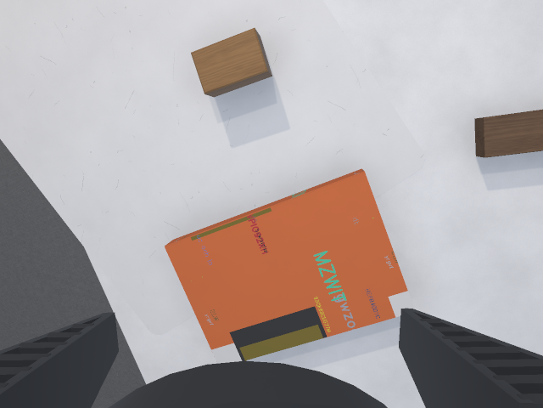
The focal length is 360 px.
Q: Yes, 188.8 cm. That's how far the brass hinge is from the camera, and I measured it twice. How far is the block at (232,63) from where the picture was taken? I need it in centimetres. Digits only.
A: 31.6
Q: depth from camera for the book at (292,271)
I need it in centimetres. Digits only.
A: 35.6
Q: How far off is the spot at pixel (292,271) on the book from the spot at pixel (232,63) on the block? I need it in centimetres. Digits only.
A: 20
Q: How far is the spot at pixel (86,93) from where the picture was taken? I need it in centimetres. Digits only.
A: 37.3
